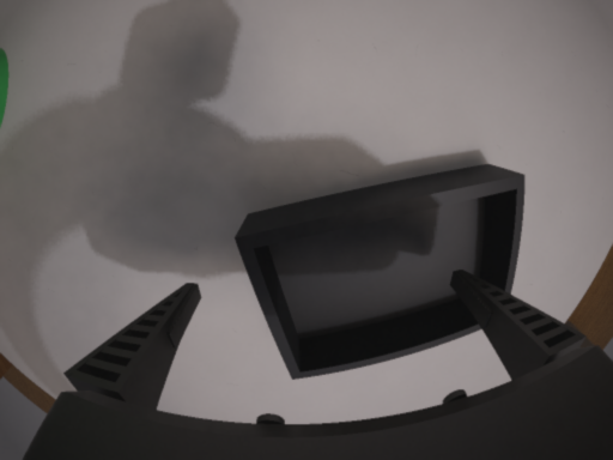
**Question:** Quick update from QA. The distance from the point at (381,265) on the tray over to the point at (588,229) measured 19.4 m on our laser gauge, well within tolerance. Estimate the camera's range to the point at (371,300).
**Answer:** around 13.4cm

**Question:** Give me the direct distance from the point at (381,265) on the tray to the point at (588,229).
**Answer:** About 19.4cm, going by the photo. Is 19.4 m a typo?

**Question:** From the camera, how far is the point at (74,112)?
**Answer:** around 9.3cm

